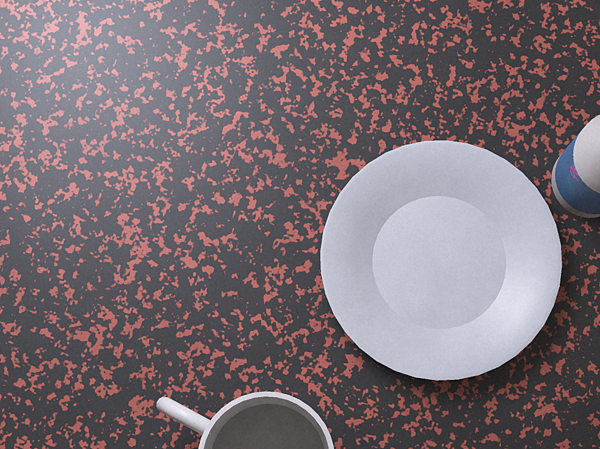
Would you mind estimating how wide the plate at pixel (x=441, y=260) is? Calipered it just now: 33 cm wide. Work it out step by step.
Physical span = 33.0 cm (your figure)
There's nothing to calculate: the width is 33.0 cm.
